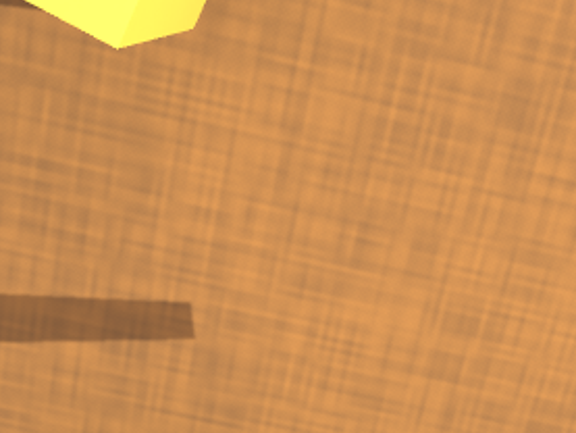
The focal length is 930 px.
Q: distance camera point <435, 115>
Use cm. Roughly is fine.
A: approx. 14 centimetres
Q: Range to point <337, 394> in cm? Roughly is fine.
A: approx. 15 centimetres
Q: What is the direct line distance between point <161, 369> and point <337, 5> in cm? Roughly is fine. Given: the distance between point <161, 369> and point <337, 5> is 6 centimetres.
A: 6 centimetres
